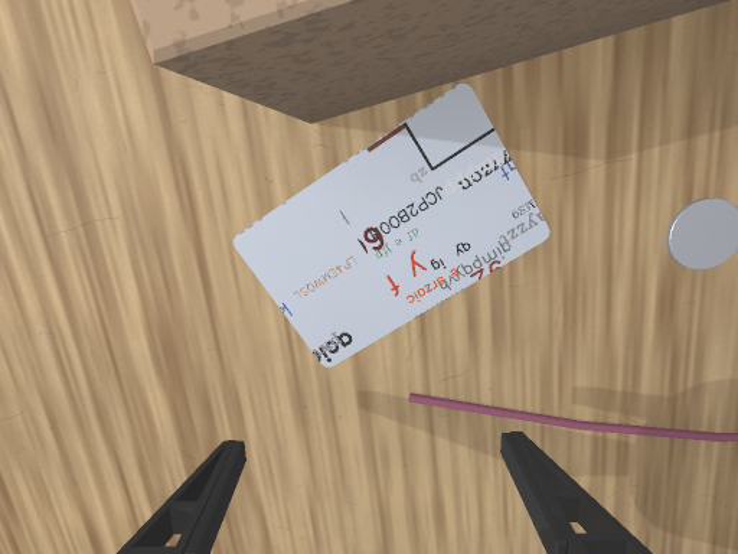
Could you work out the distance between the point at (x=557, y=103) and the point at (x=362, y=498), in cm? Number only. 15
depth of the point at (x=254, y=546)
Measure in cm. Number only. 17.7
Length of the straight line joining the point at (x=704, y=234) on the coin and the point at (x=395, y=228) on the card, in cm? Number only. 9.4
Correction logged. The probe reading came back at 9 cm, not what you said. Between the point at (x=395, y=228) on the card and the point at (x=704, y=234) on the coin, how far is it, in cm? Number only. 9
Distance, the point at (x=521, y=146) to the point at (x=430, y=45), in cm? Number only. 7.3
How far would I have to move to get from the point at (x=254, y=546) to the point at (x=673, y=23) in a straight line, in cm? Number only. 21.4
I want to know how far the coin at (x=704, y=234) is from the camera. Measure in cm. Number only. 13.2
